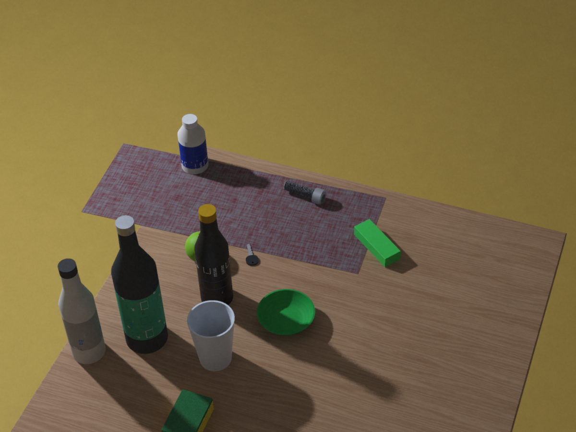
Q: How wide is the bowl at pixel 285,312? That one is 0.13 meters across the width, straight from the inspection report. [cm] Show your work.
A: Actual size ~ 13.0 cm (your figure)
So the width is 13.0 cm.
